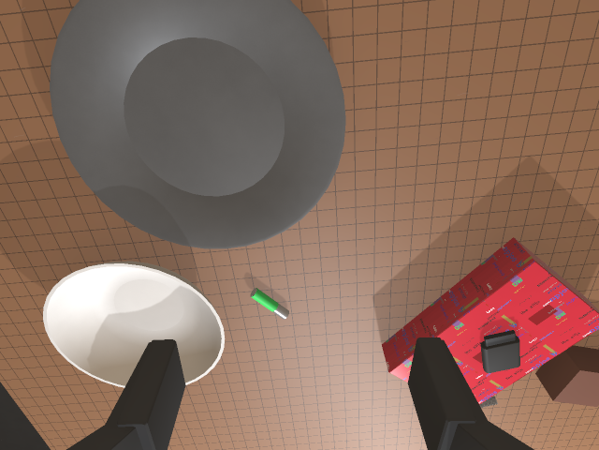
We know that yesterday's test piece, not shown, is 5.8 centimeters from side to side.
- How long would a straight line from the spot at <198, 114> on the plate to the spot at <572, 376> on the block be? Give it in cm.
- I'd say 45.3 centimeters.
